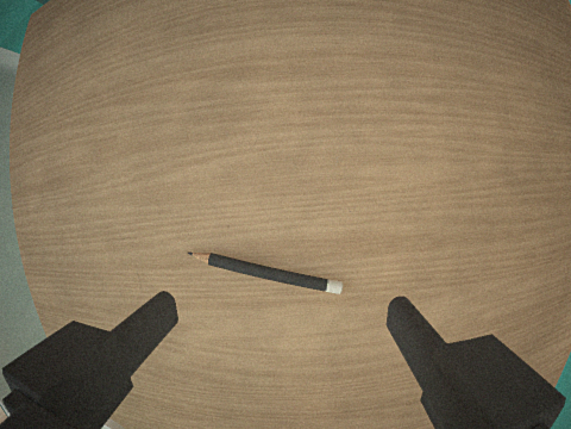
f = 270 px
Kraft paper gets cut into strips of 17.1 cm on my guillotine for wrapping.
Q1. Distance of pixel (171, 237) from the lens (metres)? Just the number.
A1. 0.228

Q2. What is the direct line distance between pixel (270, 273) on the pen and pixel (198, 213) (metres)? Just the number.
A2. 0.079

